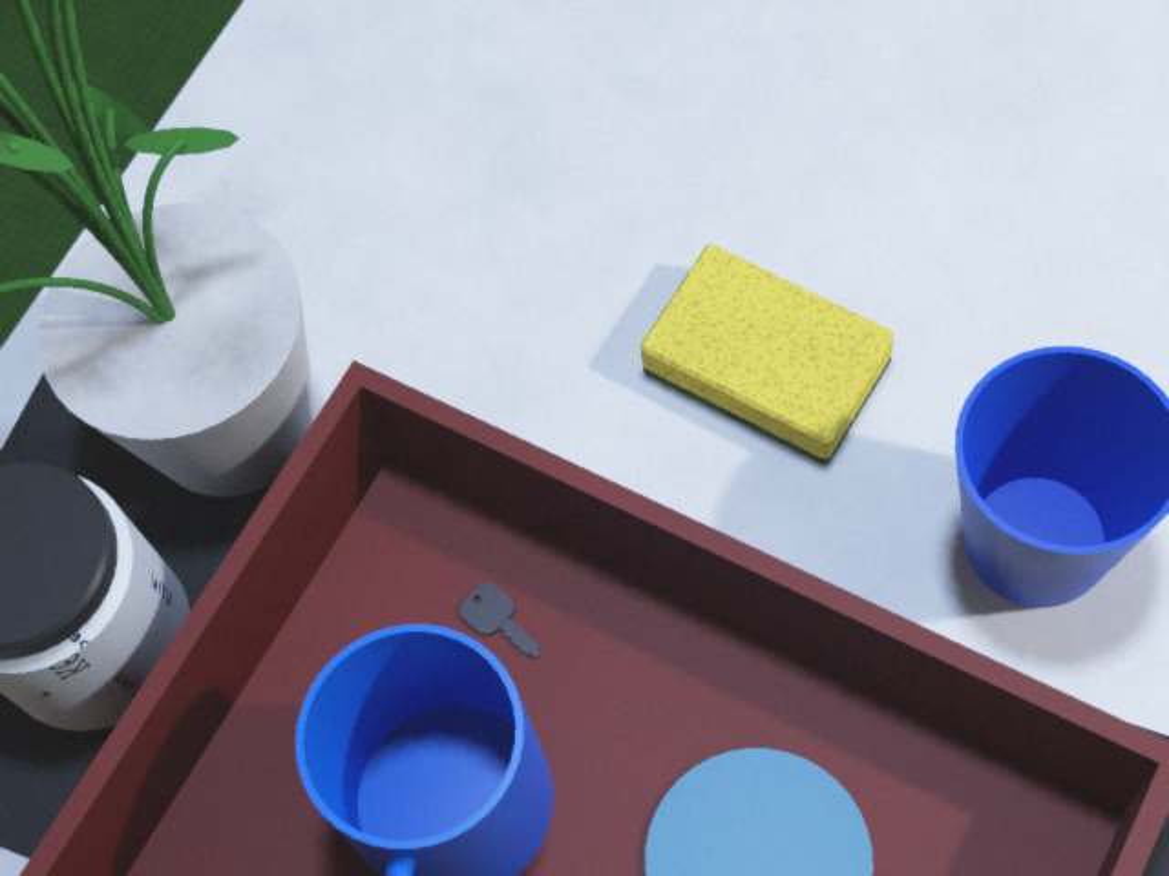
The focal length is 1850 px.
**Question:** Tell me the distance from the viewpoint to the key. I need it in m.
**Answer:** 0.823 m.

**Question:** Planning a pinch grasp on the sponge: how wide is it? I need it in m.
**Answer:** 0.069 m.

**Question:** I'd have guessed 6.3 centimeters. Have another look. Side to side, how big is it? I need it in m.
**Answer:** 0.069 m.

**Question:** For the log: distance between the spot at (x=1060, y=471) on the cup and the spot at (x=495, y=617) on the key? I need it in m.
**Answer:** 0.259 m.

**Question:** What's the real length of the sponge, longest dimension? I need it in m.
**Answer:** 0.102 m.

